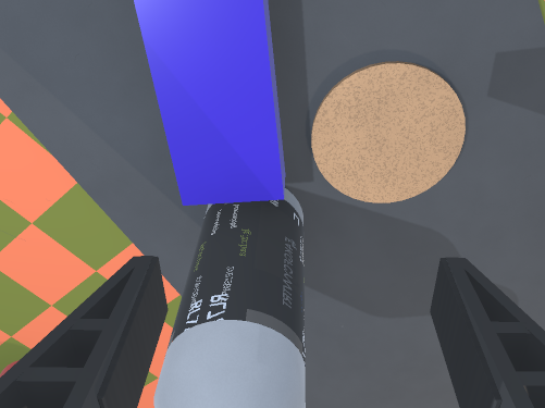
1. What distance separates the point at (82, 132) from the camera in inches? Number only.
12.6
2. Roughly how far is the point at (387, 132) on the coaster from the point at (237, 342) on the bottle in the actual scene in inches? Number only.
6.4
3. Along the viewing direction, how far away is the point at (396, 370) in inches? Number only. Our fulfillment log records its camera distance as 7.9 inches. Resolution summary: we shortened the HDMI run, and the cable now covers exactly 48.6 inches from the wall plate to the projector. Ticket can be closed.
7.9
